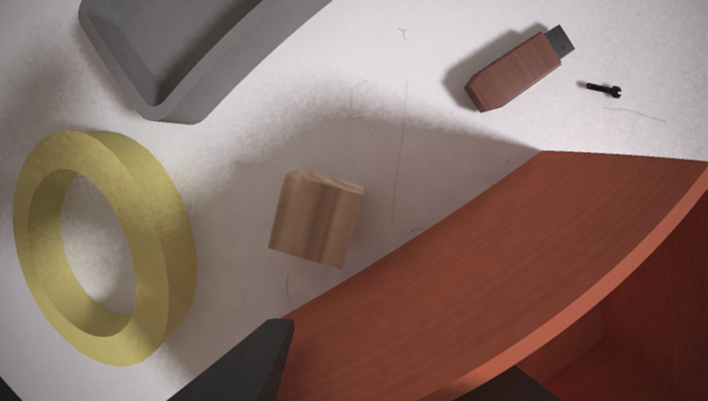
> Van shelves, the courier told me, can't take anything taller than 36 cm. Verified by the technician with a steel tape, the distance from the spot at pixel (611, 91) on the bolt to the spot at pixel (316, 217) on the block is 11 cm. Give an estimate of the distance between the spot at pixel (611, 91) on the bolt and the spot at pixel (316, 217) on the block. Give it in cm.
11cm.
